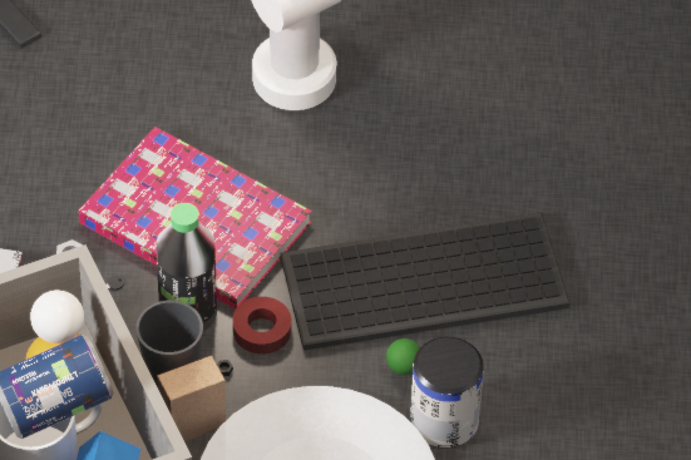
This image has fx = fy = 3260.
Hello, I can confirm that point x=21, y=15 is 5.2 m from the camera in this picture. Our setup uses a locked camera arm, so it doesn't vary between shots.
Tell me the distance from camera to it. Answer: 5.2 m
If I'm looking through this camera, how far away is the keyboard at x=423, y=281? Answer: roughly 4.9 m
